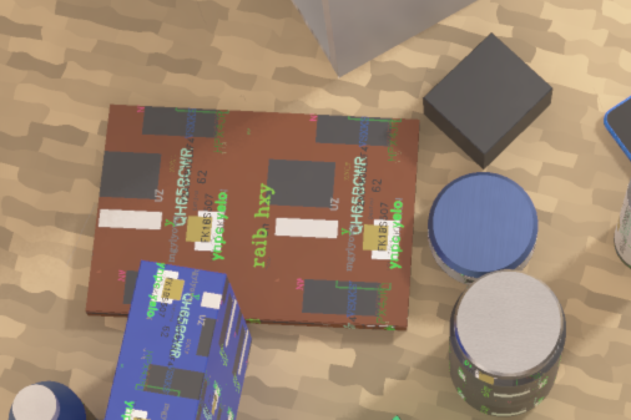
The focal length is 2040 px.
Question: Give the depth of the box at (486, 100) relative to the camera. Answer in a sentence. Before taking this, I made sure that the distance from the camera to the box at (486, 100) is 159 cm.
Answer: The scene depth at the box at (486, 100) is 159 cm.

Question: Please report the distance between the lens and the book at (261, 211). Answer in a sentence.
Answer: Seen from the camera, the book at (261, 211) lies at a depth of 158 cm.

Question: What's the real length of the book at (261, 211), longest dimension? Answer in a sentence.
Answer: The overall length of the book at (261, 211) works out to 25 cm.

